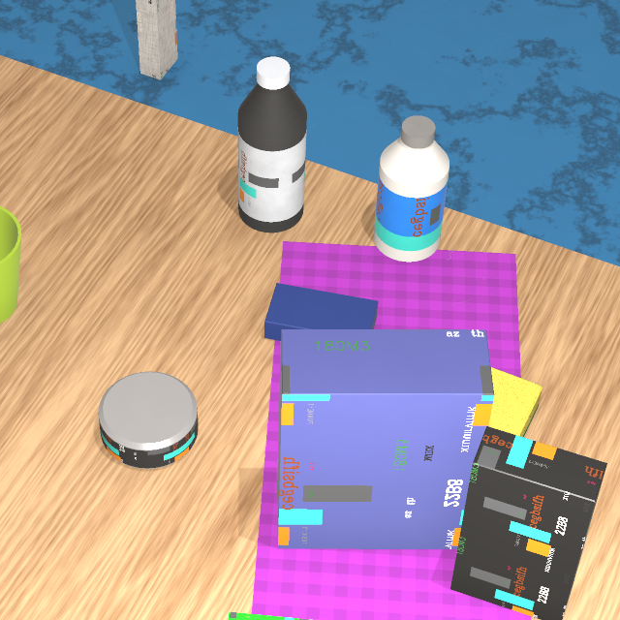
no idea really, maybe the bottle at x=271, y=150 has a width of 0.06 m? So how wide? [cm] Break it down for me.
Depth ~ 151.8 cm
Edge pixels: (238, 144), (305, 144)
Size in the image = 305 - 238 = 67 px
Focal length ~ 1640 px
Real size = depth * size in the image / focal length = 151.8 * 67 / 1640 = 6.2 cm
